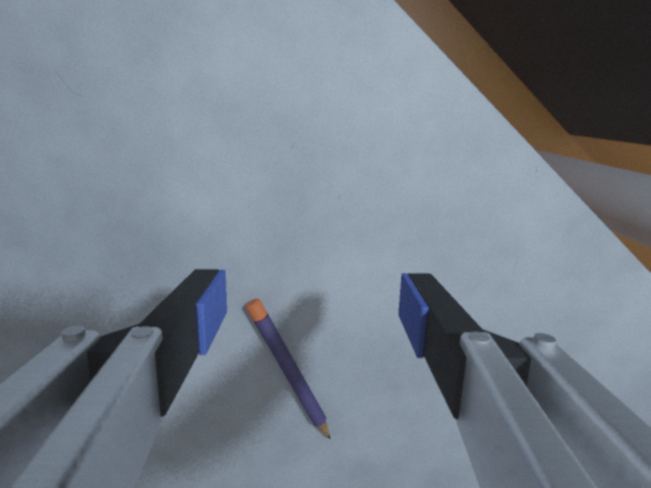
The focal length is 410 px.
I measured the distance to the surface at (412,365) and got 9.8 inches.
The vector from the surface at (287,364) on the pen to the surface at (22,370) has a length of 6.6 inches.
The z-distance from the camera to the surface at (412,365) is 9.8 inches.
